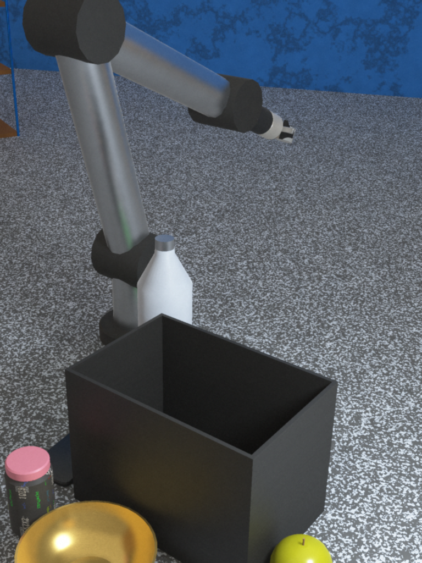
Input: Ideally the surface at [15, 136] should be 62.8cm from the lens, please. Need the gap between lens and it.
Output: Close to 281.6cm.
